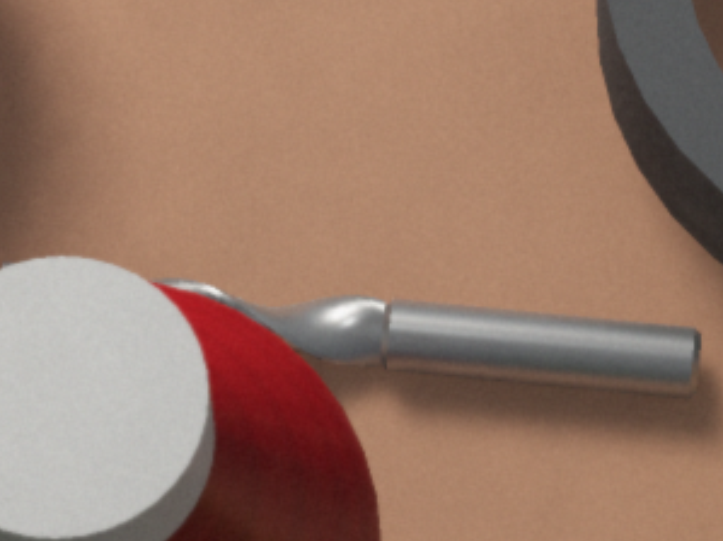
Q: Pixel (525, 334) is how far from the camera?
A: 62.9 centimeters.
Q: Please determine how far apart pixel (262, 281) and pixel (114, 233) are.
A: The distance is about 2.2 centimeters.
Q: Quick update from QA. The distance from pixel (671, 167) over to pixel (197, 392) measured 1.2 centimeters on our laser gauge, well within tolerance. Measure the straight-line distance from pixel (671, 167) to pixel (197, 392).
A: That 1.2 centimeters doesn't fit this picture. I'd estimate 17.6 centimeters.
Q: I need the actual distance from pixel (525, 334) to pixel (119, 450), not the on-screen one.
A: I'd say 17 centimeters.
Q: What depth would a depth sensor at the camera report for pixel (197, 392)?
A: It's about 46.8 centimeters away.
